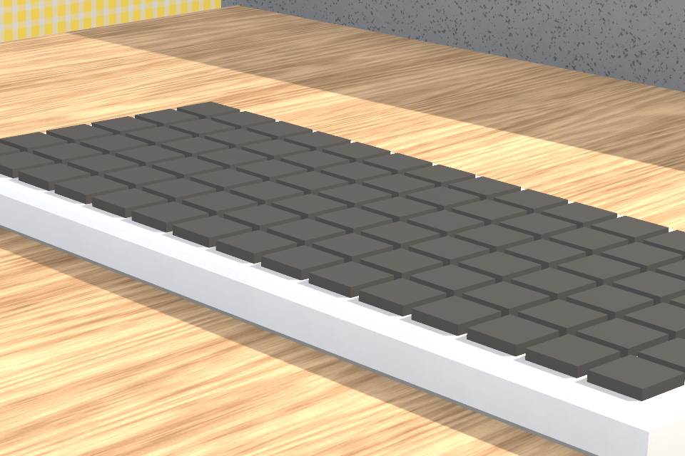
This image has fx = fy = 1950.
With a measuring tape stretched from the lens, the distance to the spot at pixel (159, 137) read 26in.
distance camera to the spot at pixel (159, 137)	26in.
